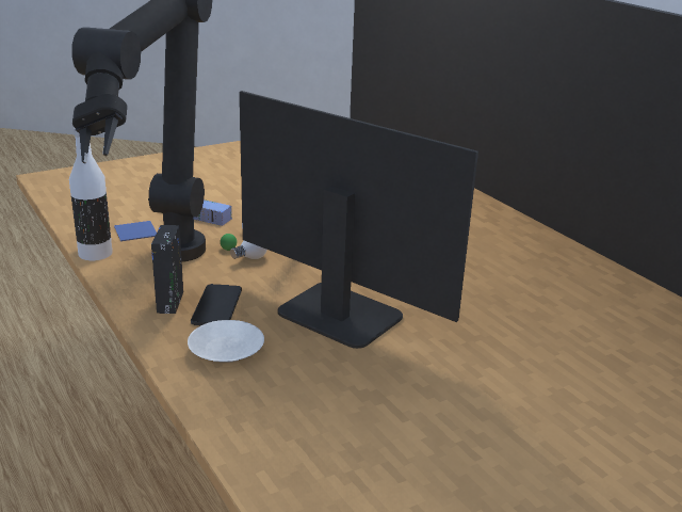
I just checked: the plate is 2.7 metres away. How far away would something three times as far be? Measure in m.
8.1 metres.
